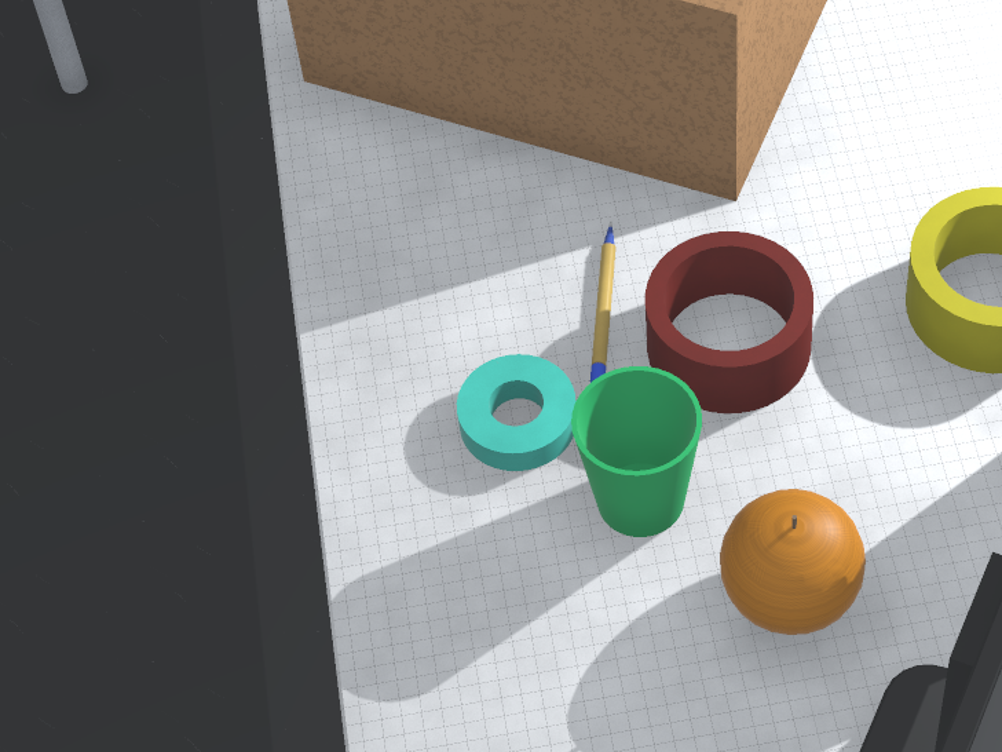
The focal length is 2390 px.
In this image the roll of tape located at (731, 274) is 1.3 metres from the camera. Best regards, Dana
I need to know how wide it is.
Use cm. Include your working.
Depth ≈ 130.0 cm (from the question)
Edge pixels: (646, 322), (811, 322)
Size in the image = 811 - 646 = 165 px
Real size = depth · size in the image / focal length = 130.0 · 165 / 2390 = 9.0 cm
